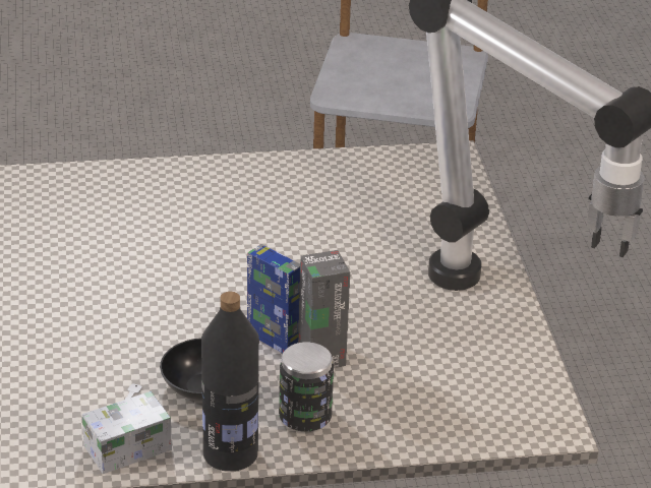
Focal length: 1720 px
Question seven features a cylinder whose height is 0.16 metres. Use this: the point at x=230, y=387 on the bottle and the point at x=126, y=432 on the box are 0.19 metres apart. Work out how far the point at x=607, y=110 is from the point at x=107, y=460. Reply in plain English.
I get 0.95 metres.
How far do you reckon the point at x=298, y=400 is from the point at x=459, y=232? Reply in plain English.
0.48 metres
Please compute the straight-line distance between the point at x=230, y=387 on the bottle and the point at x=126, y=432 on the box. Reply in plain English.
Using the given value, 0.19 metres.
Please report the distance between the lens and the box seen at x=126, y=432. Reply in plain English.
That's 2.65 metres.
